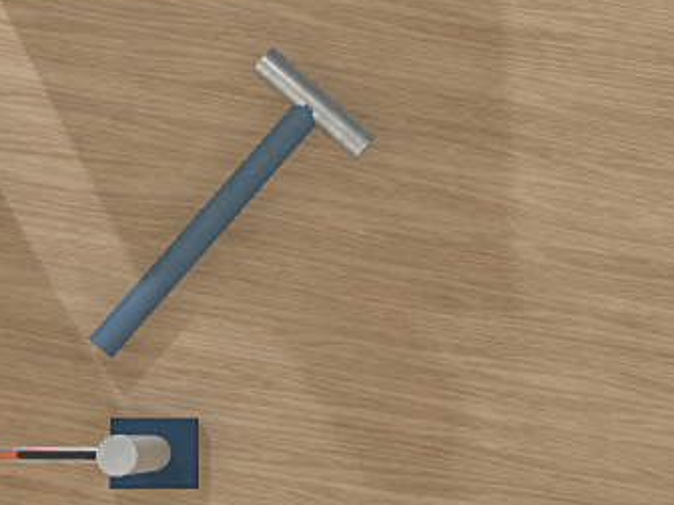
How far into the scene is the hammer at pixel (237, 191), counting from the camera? Around 2.24 m
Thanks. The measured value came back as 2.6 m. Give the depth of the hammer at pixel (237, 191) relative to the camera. 2.6 m
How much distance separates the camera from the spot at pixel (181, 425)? Around 2.6 m
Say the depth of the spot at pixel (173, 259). Around 2.6 m
